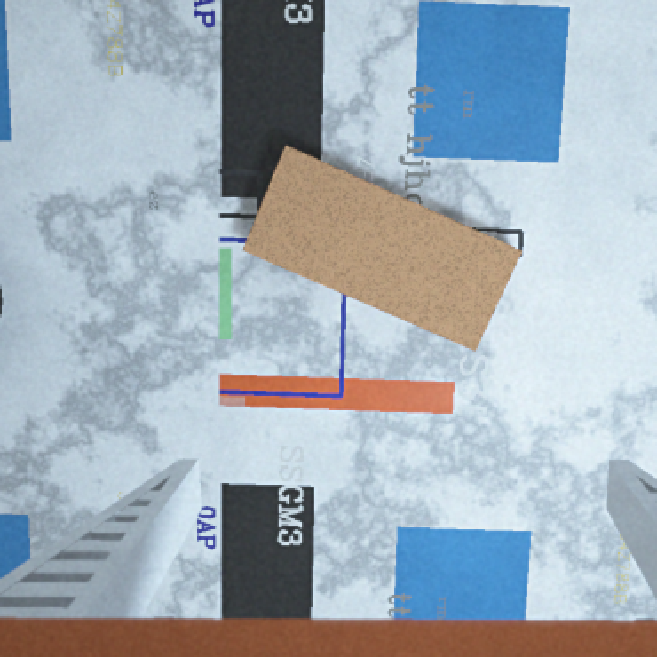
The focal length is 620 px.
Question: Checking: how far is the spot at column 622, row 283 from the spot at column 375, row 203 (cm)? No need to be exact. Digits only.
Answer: 16

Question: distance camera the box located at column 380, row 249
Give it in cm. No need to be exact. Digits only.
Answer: 34

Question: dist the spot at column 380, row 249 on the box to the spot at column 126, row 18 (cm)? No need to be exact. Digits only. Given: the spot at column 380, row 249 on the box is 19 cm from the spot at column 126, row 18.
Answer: 19

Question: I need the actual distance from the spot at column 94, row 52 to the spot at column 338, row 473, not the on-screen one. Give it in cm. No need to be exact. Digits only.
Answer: 28

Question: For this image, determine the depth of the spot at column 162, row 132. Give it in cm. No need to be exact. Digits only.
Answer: 36

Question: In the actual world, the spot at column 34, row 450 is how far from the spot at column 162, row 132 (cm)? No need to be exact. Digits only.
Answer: 21

